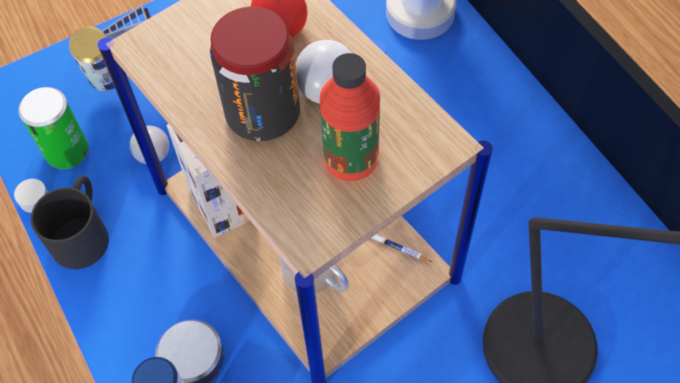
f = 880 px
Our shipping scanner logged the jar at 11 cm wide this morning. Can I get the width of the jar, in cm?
11 cm.
